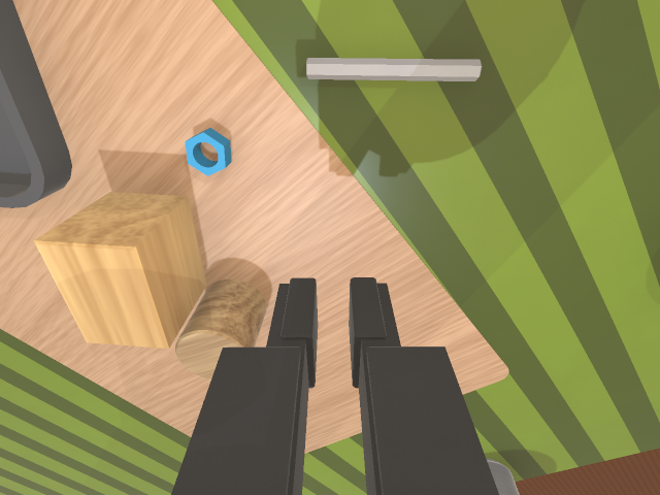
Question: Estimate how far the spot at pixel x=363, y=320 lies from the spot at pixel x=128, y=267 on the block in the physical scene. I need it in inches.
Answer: Approximately 4.4 inches

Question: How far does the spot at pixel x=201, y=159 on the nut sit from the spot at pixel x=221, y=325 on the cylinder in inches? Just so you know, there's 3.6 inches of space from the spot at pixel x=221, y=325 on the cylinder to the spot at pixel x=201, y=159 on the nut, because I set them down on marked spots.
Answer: 3.6 inches

